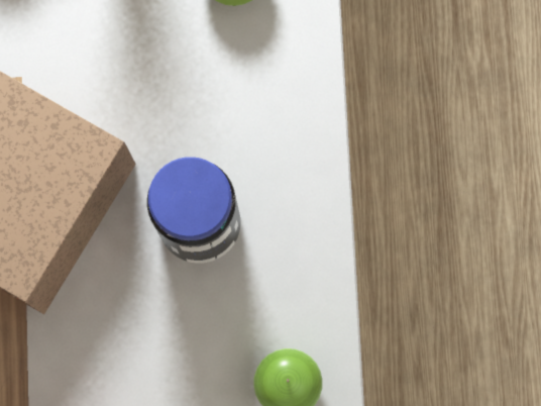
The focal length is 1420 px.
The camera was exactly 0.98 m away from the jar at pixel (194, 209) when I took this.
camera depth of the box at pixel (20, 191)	1.01 m.
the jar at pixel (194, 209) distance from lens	0.98 m.
